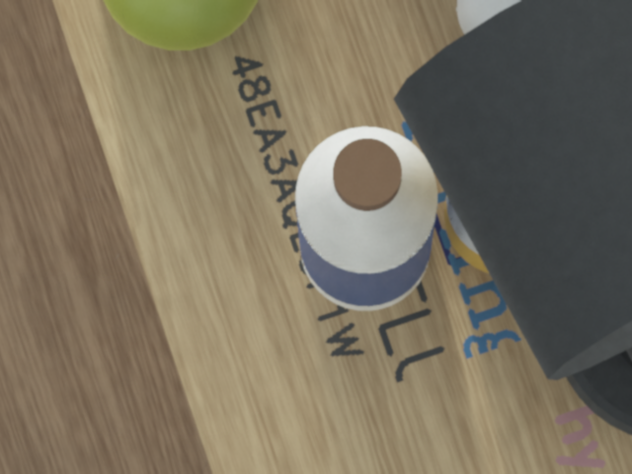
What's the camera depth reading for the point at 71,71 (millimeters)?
2324mm
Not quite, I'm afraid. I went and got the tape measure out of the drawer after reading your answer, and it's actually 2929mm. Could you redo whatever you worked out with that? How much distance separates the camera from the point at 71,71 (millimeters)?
2929mm
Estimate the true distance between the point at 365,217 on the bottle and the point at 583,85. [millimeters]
643mm
